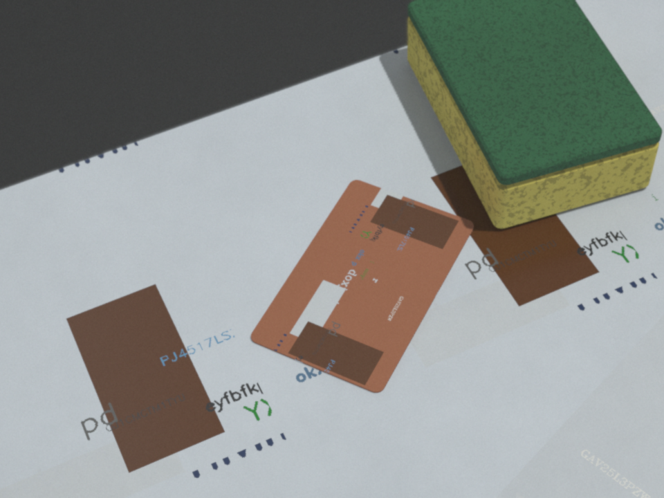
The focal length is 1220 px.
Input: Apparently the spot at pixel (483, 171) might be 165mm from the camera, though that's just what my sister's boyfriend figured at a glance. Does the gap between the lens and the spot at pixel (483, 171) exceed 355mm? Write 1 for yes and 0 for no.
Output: 1
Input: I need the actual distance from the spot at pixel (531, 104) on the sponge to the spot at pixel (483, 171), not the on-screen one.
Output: 32mm
